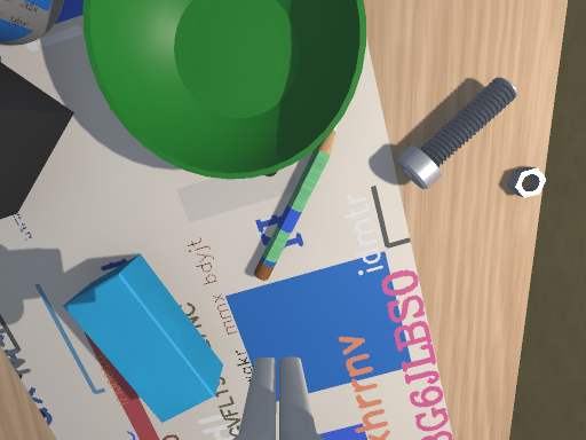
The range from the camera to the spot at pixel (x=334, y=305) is 24 cm.
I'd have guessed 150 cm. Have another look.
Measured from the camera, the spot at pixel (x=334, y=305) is 24 cm away.
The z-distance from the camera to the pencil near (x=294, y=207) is 21 cm.
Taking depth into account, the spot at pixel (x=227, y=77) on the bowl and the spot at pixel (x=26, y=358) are 24 cm apart.
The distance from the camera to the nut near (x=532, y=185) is 22 cm.
